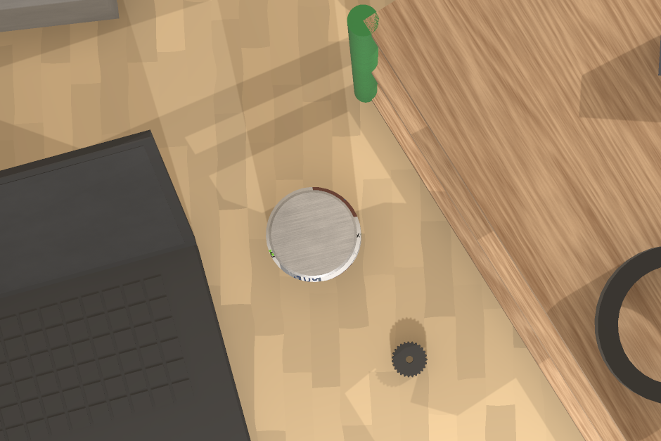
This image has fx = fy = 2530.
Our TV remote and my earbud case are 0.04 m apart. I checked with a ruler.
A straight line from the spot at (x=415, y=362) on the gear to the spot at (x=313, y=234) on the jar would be 0.19 m long.
